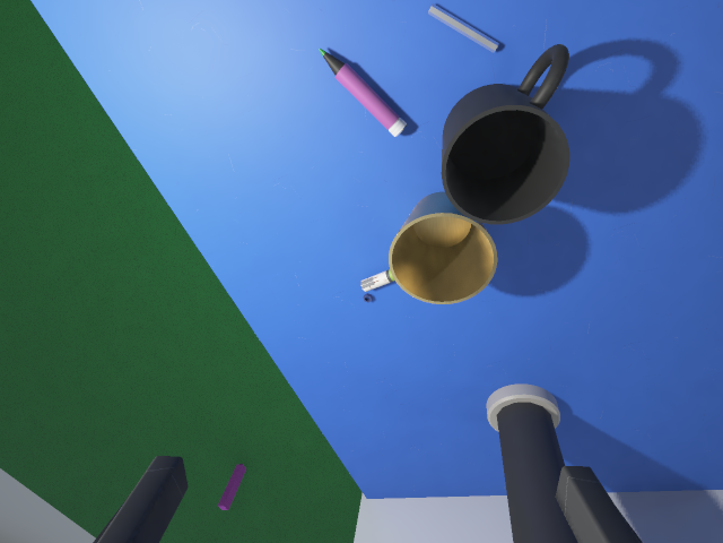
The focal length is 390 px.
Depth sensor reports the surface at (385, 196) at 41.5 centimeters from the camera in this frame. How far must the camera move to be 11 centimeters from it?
30.5 centimeters
